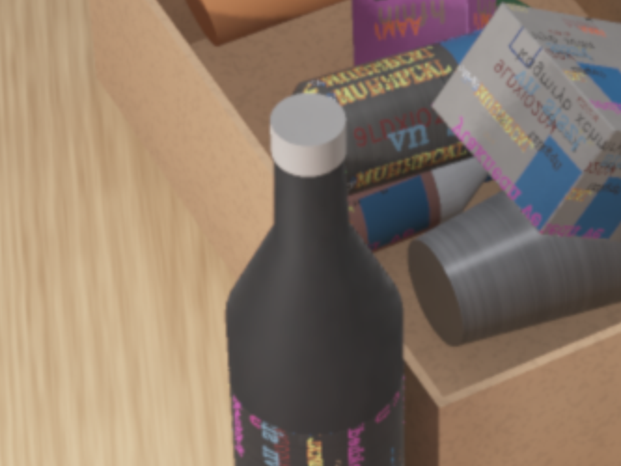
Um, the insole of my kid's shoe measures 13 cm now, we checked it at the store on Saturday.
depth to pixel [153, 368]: 157 cm
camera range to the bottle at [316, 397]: 132 cm
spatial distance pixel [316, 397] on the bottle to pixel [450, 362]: 25 cm
